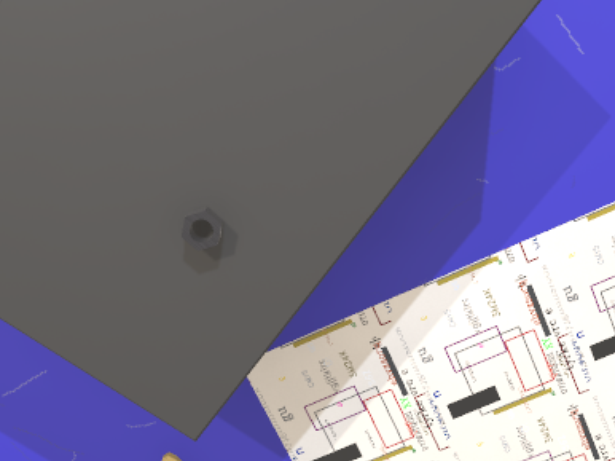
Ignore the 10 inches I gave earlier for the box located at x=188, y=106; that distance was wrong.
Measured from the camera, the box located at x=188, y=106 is 7.8 inches away.
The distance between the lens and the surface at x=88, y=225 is 8.1 inches.
